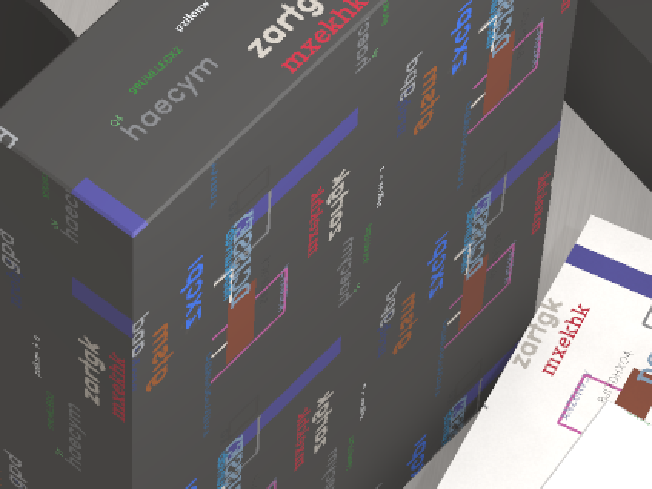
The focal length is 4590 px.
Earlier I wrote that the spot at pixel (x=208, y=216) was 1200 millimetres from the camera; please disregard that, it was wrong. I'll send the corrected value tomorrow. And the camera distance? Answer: about 1205 millimetres
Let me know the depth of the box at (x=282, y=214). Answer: about 1247 millimetres
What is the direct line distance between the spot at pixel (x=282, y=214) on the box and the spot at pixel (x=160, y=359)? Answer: about 52 millimetres
